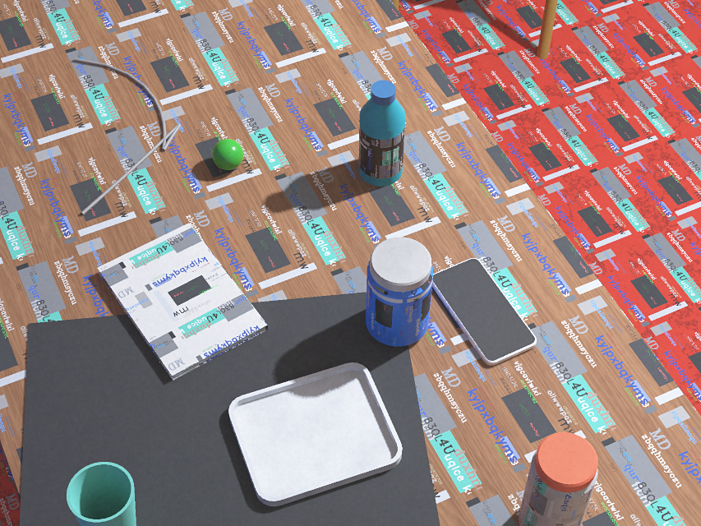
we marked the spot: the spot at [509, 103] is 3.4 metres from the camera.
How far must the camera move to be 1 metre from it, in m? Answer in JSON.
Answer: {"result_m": 2.4}
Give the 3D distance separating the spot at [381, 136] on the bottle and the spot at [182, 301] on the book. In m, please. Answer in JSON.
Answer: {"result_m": 0.4}
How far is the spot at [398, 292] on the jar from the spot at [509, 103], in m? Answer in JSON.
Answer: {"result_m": 1.9}
